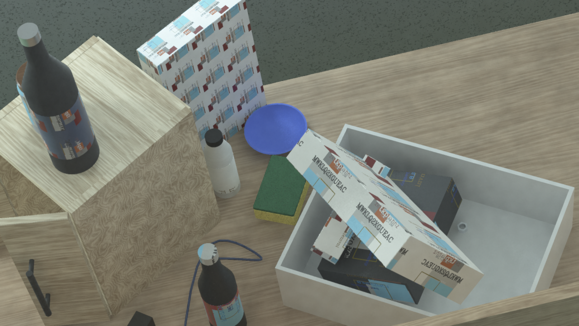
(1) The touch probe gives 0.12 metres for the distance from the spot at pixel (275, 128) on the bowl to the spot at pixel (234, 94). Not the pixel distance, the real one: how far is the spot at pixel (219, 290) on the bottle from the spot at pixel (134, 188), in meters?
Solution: 0.22 metres
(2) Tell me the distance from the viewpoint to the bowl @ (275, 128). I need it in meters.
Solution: 2.96 metres
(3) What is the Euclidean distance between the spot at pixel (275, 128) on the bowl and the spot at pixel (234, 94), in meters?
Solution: 0.12 metres
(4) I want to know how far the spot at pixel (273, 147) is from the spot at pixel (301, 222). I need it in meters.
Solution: 0.28 metres
